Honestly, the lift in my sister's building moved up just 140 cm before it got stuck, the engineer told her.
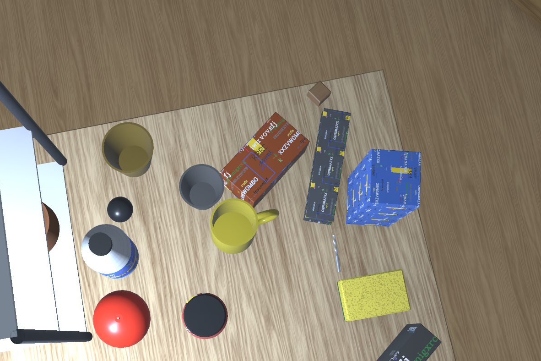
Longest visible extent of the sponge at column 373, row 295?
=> 9.9 cm
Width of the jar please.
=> 6.1 cm
